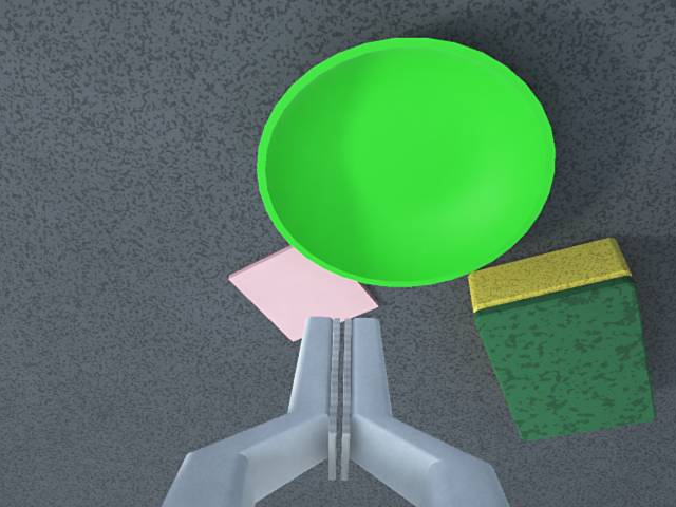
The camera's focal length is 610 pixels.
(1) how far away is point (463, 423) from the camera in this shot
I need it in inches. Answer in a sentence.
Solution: It's about 14.3 in away.
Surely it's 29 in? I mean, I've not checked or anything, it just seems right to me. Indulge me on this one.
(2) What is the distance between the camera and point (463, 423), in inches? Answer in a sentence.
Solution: I'd estimate 14.3 in.
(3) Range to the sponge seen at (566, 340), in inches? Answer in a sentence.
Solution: I'd estimate 10.5 in.
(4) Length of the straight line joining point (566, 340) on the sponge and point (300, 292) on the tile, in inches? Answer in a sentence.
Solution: That's roughly 4.8 in.
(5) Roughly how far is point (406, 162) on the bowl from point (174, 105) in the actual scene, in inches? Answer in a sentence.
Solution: I get 3.7 in.
